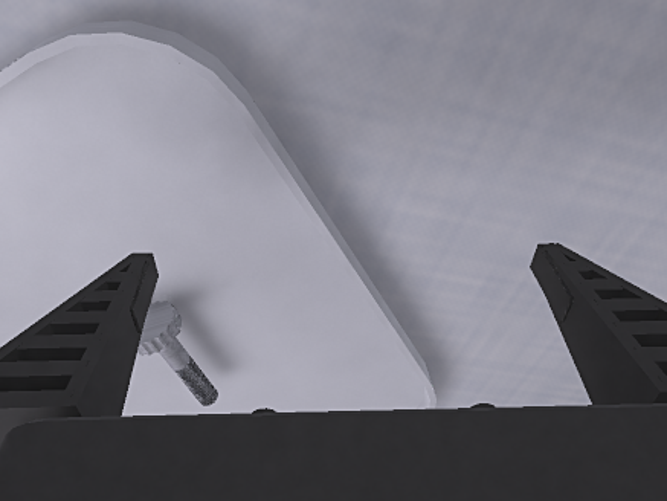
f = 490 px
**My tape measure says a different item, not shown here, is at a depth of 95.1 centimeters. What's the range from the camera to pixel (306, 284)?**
The camera is separated from pixel (306, 284) by 17.7 centimeters.

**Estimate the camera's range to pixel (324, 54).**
The depth of pixel (324, 54) is 12.9 centimeters.

